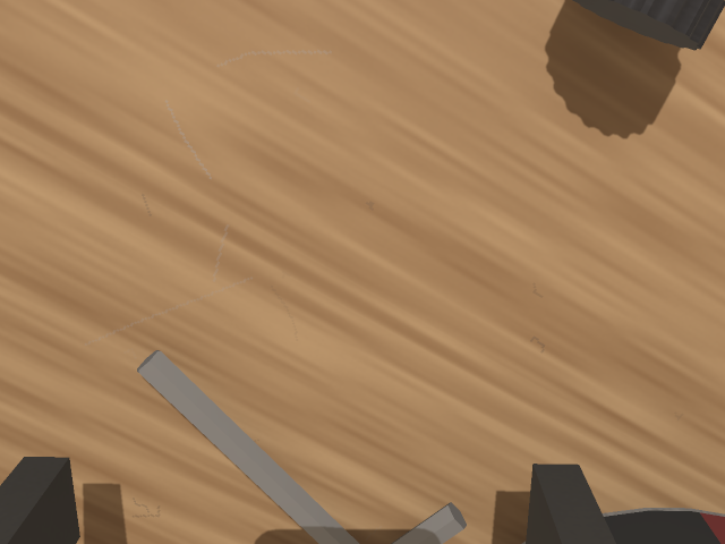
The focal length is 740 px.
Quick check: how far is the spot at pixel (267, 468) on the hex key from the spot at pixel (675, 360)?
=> 7.1 cm
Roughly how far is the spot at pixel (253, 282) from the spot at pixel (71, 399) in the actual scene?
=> 3.8 cm
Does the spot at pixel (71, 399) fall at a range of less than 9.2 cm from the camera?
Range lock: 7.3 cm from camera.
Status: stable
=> yes
